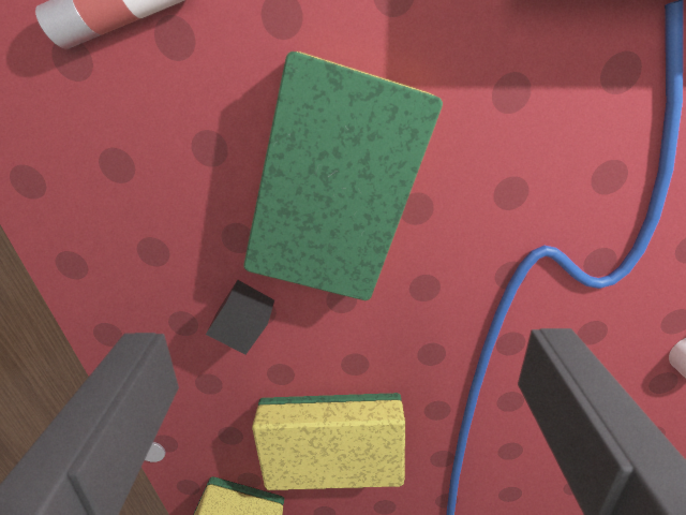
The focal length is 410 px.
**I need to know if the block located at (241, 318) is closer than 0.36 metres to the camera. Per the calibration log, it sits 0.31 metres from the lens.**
Yes

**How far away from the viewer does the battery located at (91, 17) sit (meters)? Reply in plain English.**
The depth of the battery located at (91, 17) is 0.23 metres.

